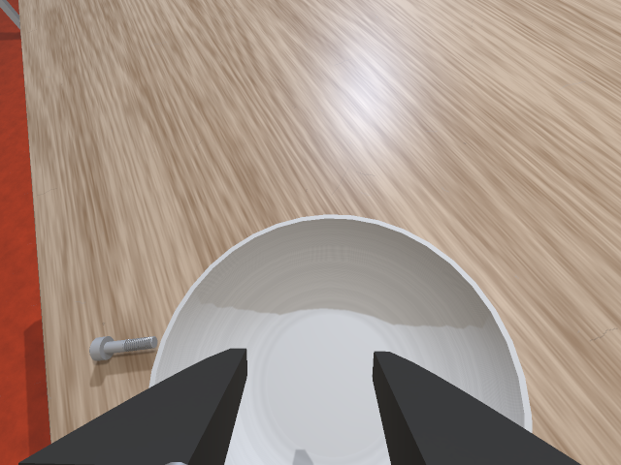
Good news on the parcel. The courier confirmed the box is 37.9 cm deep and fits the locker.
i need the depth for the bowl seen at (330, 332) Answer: 21.1 cm.
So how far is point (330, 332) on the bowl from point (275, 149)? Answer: 17.1 cm.
